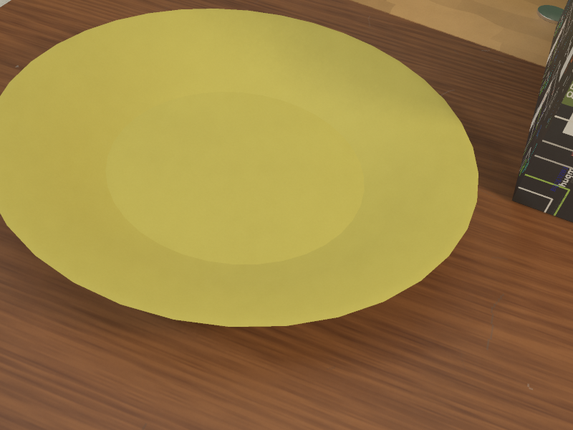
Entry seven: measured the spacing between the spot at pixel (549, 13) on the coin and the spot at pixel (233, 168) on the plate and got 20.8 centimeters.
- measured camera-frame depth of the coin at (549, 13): 32.6 centimeters.
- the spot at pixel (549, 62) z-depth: 28.2 centimeters.
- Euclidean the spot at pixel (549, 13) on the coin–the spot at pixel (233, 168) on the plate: 20.8 centimeters.
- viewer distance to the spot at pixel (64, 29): 26.7 centimeters.
